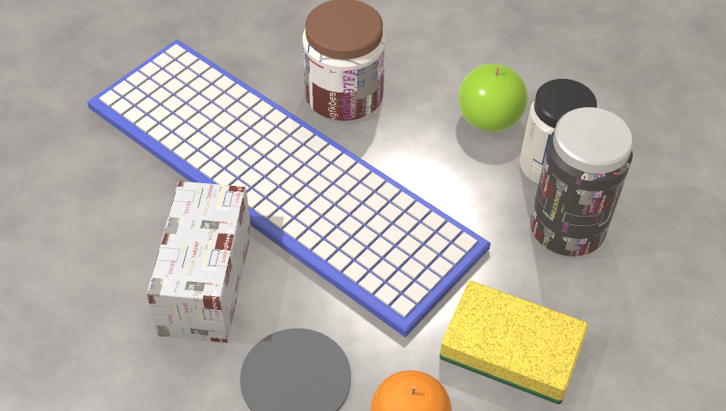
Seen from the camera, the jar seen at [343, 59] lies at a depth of 1.001 m.
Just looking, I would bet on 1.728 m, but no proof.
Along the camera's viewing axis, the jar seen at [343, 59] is 1.001 m out.
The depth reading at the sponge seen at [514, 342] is 0.873 m.
